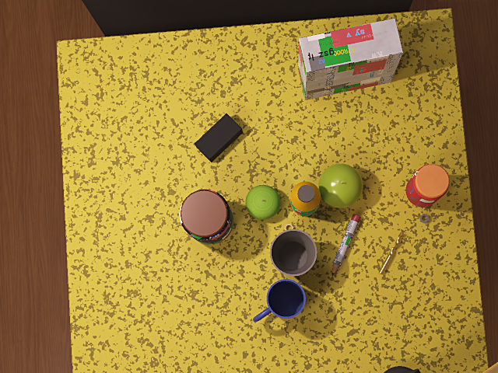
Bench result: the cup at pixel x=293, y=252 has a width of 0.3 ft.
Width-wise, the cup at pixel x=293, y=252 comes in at 0.3 ft.
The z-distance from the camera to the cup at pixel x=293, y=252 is 6.9 ft.
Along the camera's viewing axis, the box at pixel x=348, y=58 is 6.2 ft out.
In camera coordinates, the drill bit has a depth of 6.8 ft.
